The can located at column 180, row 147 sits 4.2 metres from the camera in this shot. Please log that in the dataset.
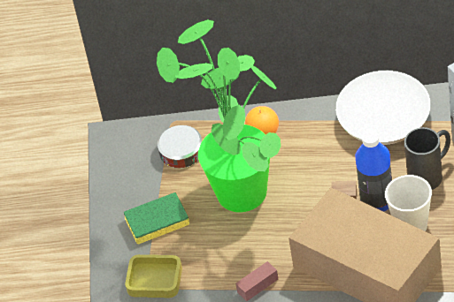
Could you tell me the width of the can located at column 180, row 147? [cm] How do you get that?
Distance = 420.0 cm, as given
Opposite edges: (157, 147), (198, 147)
Size in pixels = 198 - 157 = 41 px
Focal length ≈ 2200 px
True size = distance × size in pixels / focal length = 420.0 × 41 / 2200 = 7.8 cm
